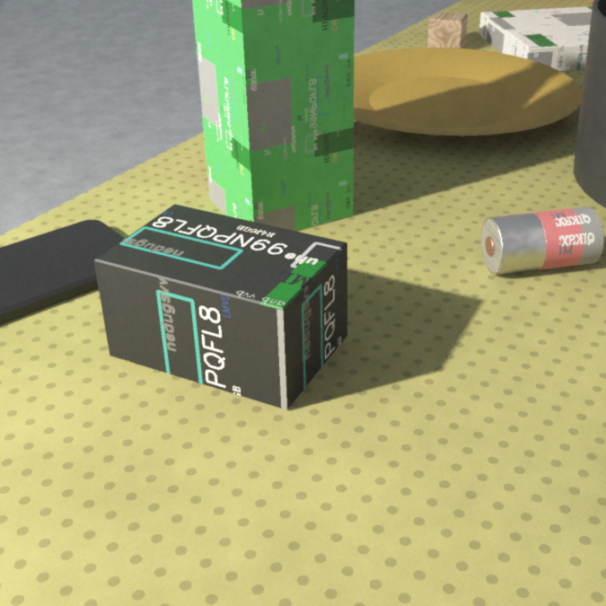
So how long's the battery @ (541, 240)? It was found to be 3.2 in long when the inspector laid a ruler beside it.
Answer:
3.2 in
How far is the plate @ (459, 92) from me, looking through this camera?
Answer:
36 in
